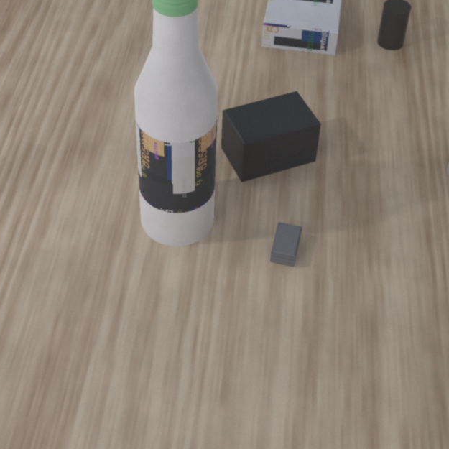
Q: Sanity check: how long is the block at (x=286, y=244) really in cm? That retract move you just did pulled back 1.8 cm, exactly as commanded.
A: 3.3
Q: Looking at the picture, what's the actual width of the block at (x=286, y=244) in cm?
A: 1.9
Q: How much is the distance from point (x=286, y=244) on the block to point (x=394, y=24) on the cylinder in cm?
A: 29.1
